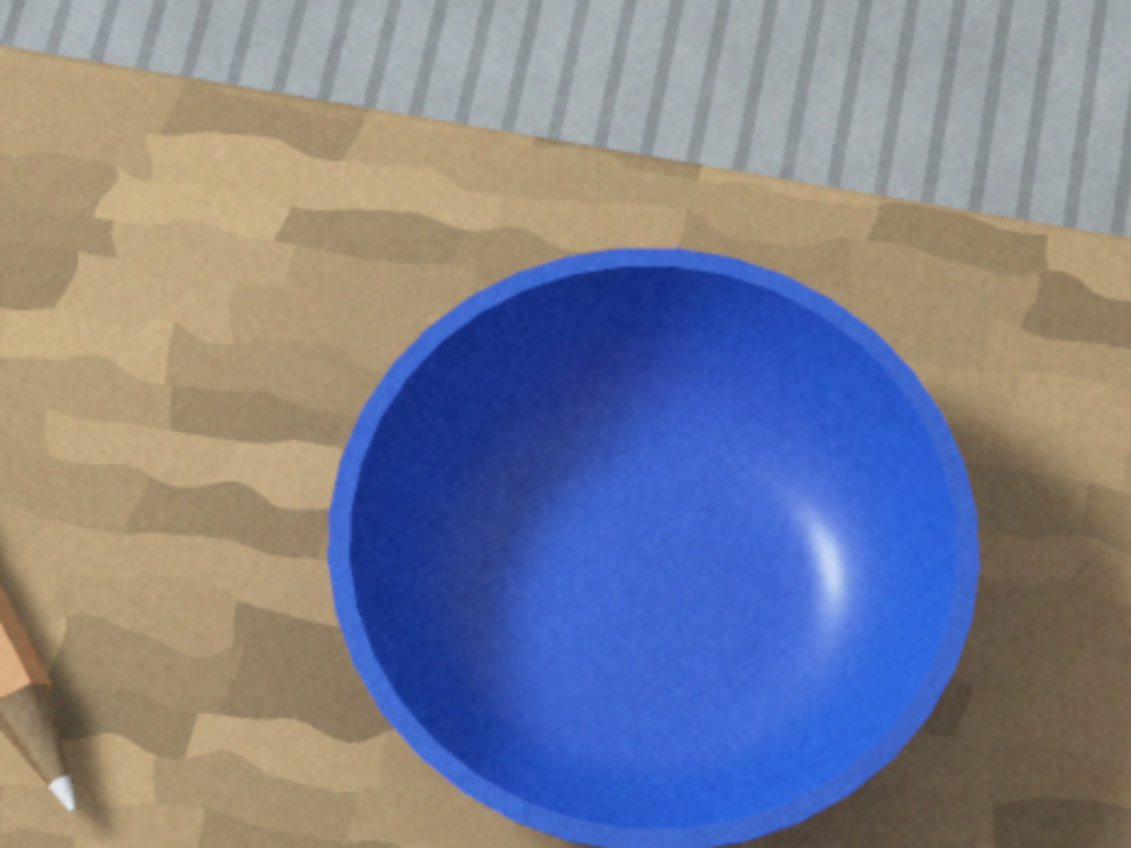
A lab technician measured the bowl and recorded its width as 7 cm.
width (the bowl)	7 cm
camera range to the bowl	39 cm
